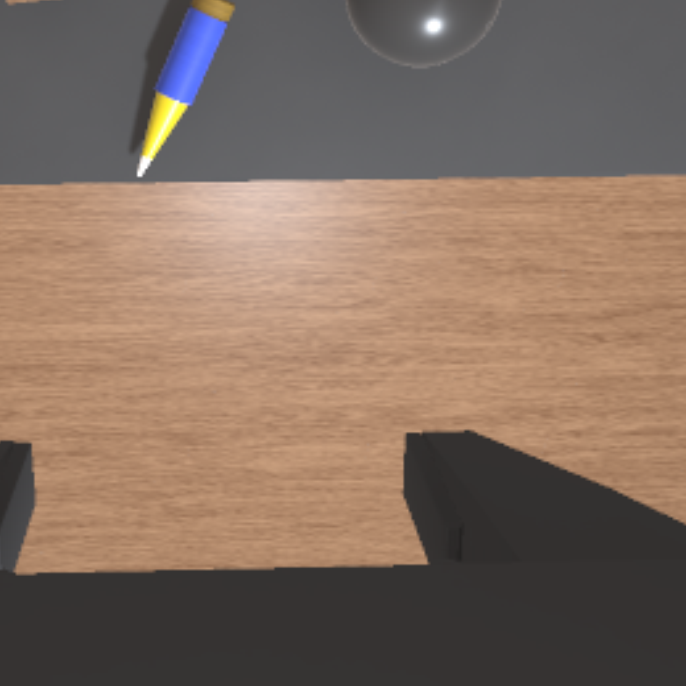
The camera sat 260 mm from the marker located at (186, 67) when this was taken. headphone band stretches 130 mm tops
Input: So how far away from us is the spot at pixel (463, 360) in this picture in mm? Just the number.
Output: 1022
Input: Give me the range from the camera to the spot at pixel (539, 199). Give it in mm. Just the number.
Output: 958
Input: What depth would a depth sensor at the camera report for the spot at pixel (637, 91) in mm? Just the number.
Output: 300
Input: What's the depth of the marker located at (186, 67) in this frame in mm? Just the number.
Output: 260
